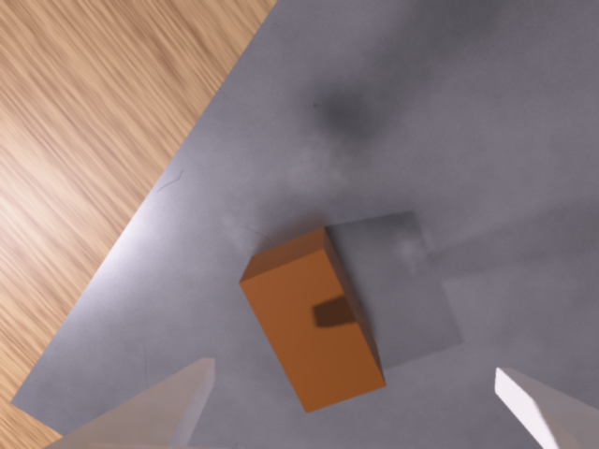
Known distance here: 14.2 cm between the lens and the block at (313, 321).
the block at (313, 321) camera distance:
14.2 cm
